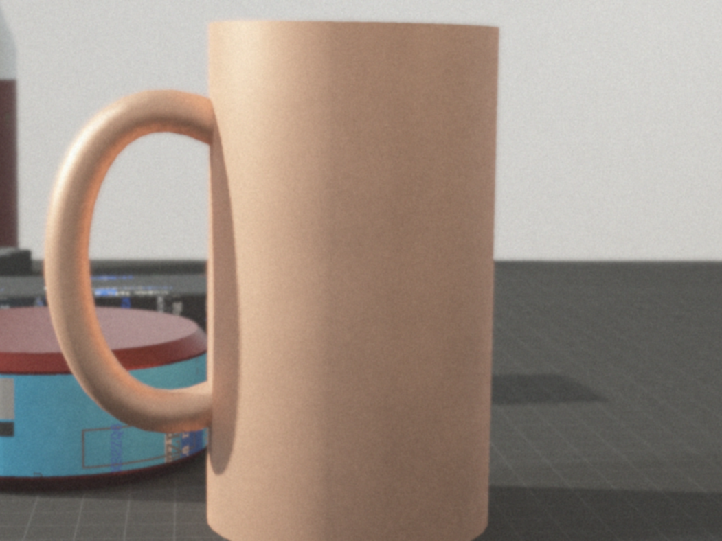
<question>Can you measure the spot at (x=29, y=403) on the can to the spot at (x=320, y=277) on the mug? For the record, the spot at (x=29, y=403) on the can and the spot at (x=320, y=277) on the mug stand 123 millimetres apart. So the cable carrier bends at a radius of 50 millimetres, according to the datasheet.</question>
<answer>123 millimetres</answer>
